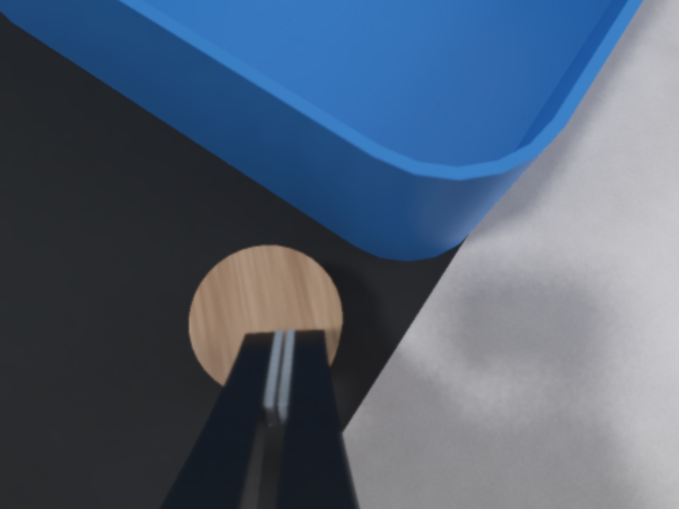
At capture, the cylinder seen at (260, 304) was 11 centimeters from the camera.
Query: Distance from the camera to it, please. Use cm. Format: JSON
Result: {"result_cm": 11}
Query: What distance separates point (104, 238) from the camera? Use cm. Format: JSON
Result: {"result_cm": 15}
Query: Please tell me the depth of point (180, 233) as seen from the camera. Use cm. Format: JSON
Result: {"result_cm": 15}
